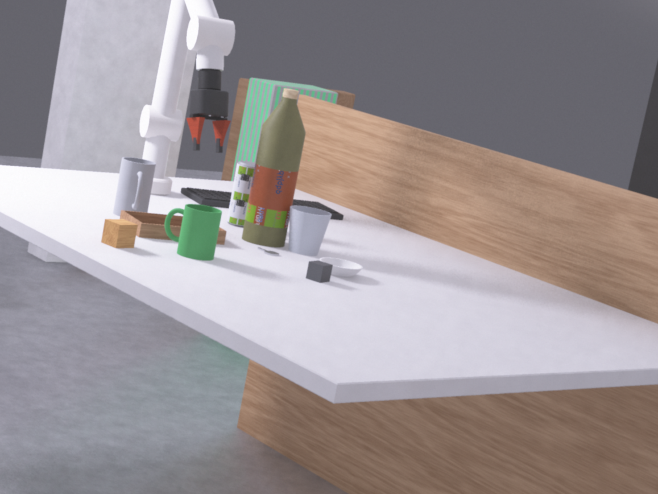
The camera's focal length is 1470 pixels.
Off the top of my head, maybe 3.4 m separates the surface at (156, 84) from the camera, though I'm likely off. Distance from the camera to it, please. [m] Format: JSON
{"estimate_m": 3.2}
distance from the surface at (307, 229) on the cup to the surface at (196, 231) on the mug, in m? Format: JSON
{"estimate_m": 0.3}
